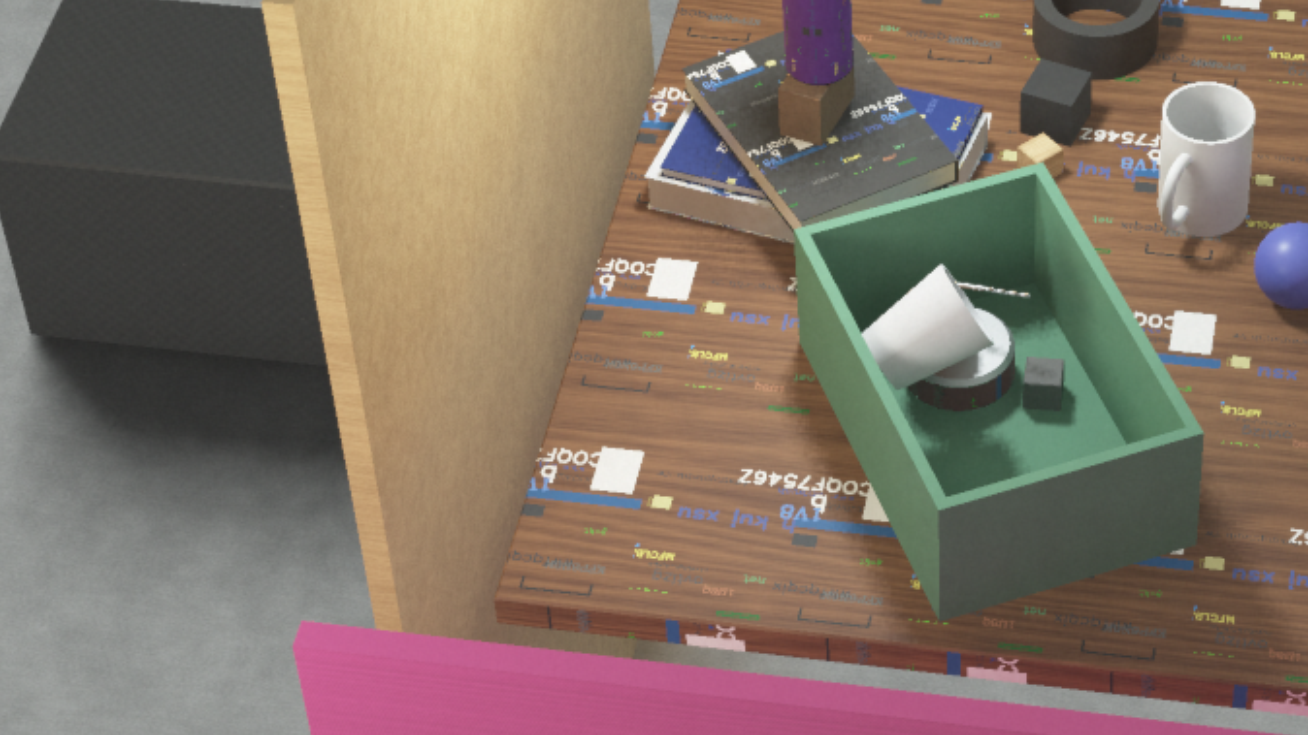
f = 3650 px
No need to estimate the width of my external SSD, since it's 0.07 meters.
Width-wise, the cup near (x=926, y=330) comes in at 0.08 meters.
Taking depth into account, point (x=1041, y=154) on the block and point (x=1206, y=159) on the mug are 0.15 meters apart.
